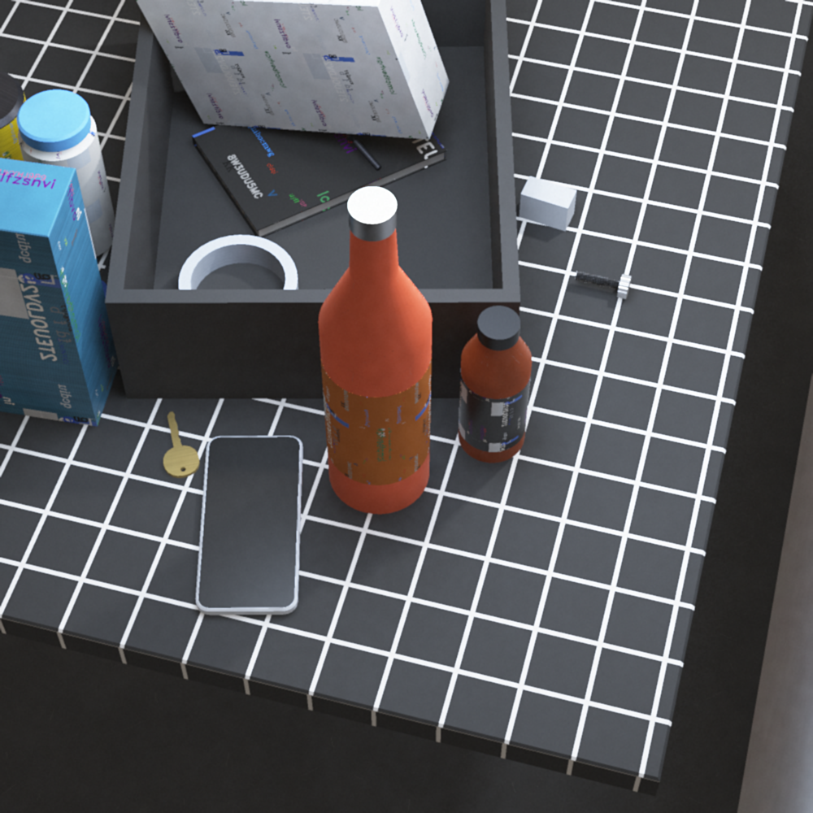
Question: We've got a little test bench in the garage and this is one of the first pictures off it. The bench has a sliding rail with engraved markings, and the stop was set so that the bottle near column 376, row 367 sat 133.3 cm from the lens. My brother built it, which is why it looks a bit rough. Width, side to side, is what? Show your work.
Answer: Distance from the camera = 133.3 cm, as given
Opposite edges: (320, 350), (431, 350)
Span in the image = 431 - 320 = 111 px
Focal length ~ 1750 px
Actual span = distance from the camera * span in the image / focal length = 133.3 * 111 / 1750 = 8.5 cm
